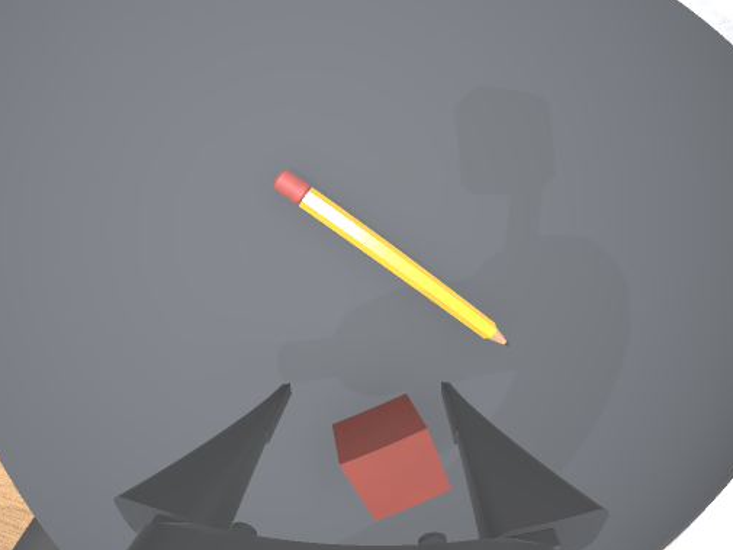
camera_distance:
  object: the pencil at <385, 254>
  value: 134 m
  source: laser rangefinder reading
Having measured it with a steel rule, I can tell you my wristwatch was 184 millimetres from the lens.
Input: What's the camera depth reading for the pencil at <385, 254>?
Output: I think there's been a mix-up: it looks like 134 millimetres, not 134 m.
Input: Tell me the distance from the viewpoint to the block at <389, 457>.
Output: 126 millimetres
